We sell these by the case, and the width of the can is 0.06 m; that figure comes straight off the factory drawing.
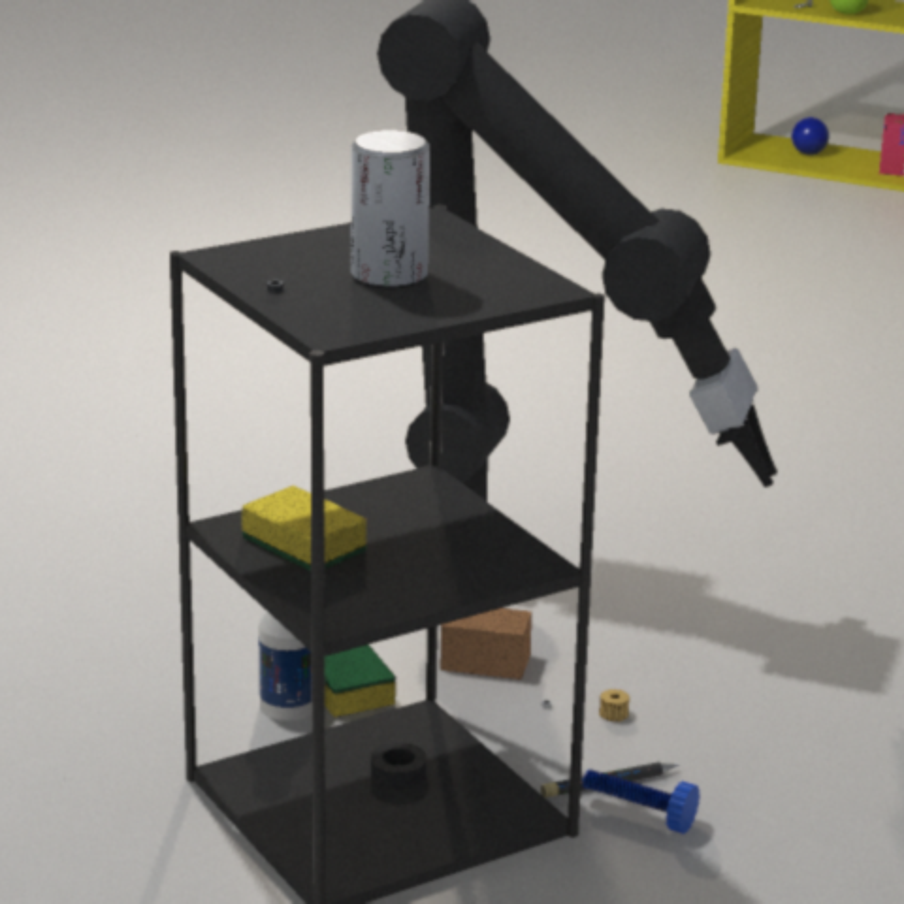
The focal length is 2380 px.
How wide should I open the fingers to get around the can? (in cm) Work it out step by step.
Physical size = 6.0 cm, as given
So the width is 6.0 cm.
